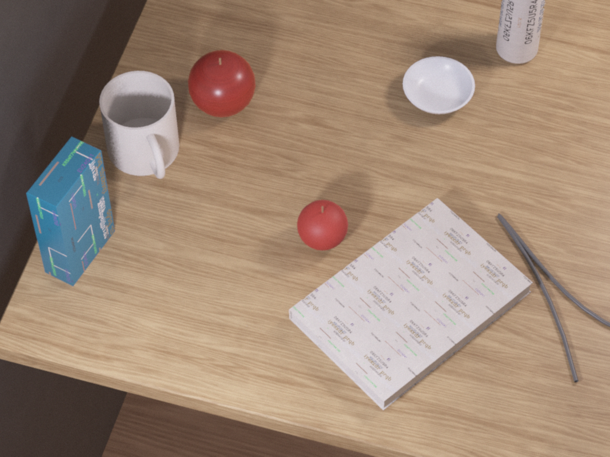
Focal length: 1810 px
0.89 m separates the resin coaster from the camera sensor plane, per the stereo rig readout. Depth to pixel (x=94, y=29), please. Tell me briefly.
The depth of pixel (x=94, y=29) is 2.38 m.

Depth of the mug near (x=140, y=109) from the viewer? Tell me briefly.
The mug near (x=140, y=109) sits 2.23 m from the camera.

